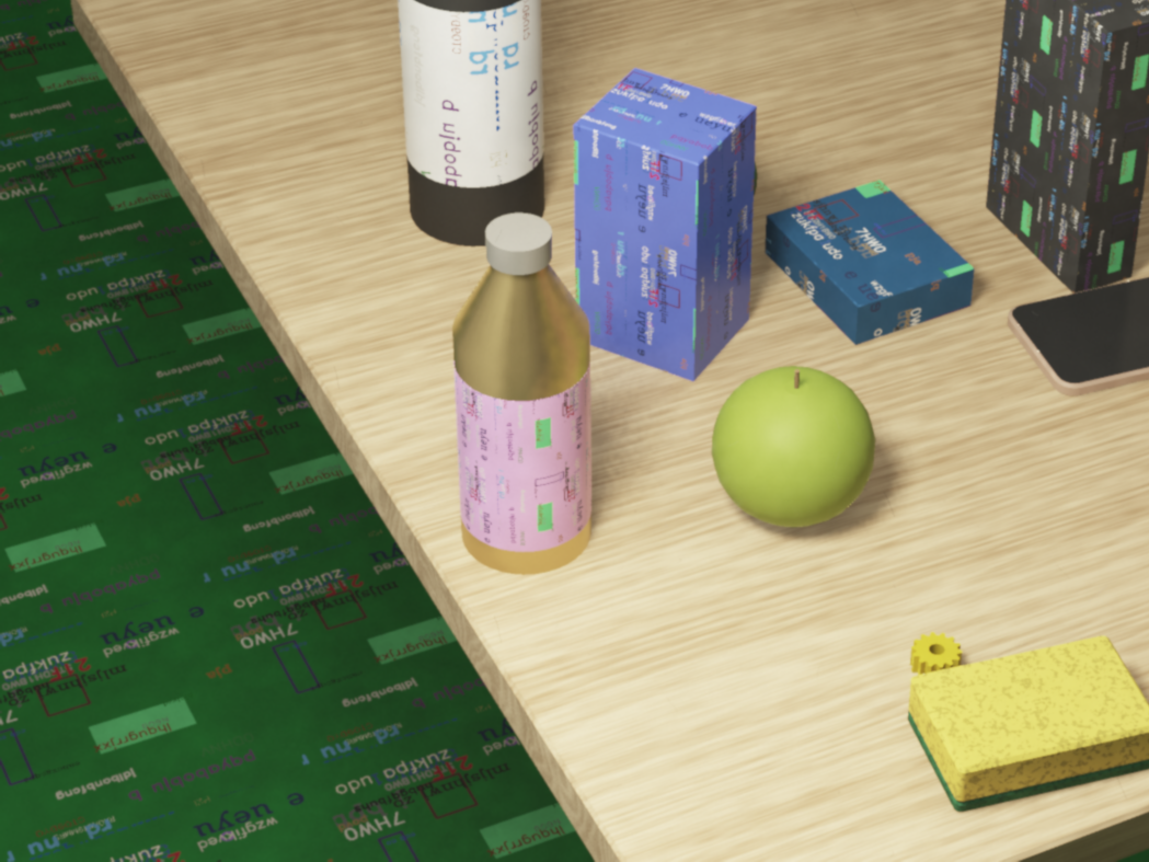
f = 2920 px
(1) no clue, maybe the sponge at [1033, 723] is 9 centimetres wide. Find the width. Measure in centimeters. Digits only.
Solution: 7
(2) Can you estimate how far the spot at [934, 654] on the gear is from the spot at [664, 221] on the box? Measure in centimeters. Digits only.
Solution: 27
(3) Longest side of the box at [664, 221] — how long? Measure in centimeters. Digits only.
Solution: 15
